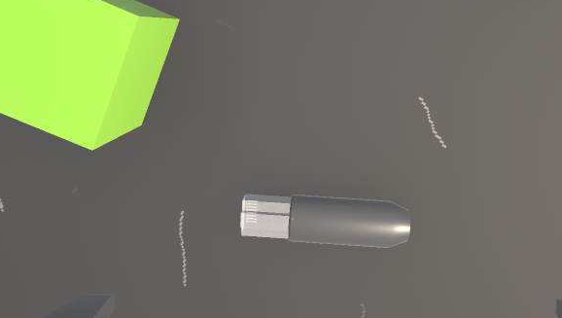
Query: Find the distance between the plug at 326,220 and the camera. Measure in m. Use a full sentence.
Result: Relative to the camera, the plug at 326,220 sits at a depth of 0.16 m.
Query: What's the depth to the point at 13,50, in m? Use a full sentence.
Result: The camera is separated from the point at 13,50 by 0.132 m.
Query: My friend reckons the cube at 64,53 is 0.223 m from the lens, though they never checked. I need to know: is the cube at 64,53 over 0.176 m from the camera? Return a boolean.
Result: false
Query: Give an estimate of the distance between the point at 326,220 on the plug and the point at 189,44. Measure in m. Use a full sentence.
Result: The 3D distance between the point at 326,220 on the plug and the point at 189,44 comes to 0.069 m.
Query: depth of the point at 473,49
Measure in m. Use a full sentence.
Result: The point at 473,49 has a depth from the camera of 0.157 m.
